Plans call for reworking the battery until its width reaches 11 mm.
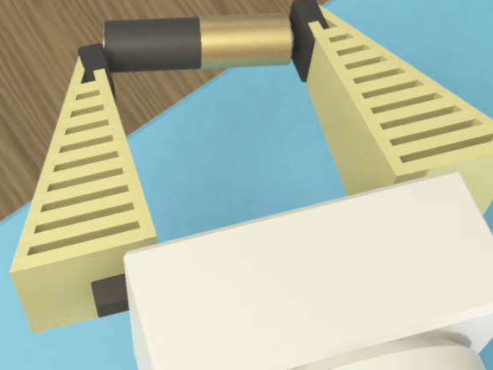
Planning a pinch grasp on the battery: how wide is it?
14 mm
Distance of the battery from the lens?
234 mm
